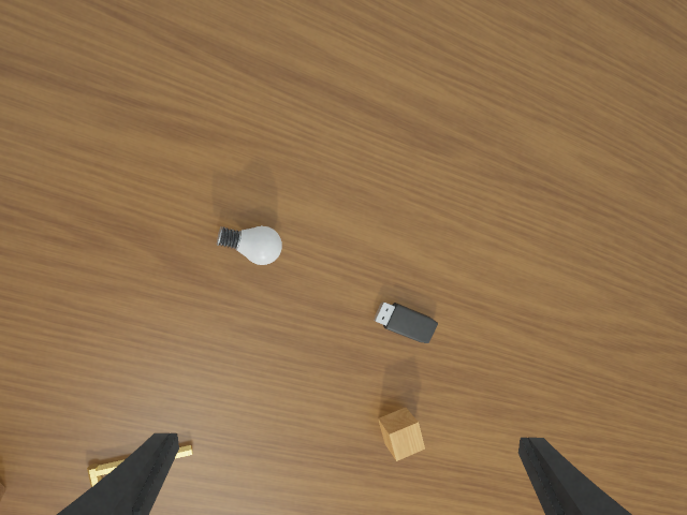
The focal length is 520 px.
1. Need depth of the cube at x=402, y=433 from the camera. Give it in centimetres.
It's about 35.5 centimetres away.
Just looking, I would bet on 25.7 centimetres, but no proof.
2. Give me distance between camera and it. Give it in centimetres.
35.5 centimetres, roughly.
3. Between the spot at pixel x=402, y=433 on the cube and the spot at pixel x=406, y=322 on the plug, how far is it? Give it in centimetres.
Around 7.6 centimetres, point to point.
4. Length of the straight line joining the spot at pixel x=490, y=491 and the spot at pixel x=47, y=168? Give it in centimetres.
Approximately 38.5 centimetres.
